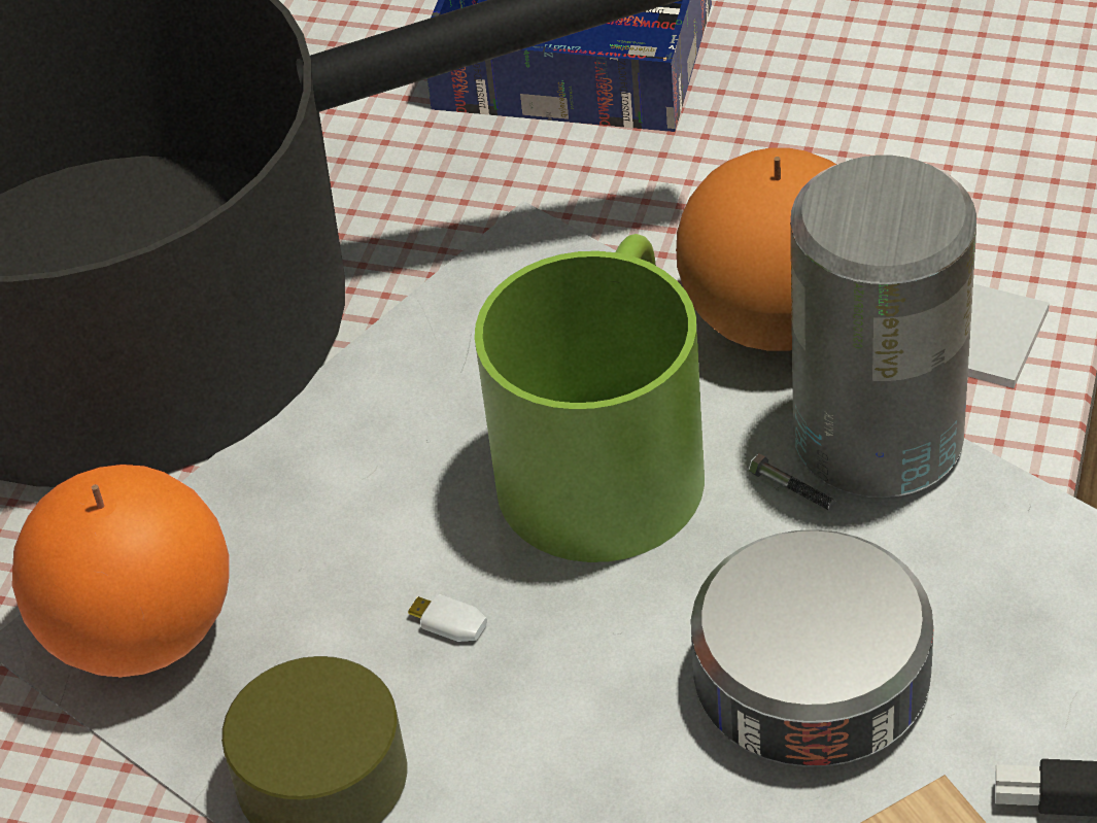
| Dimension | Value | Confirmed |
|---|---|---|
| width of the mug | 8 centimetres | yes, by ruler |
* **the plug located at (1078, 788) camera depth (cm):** 88
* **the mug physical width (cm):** 8
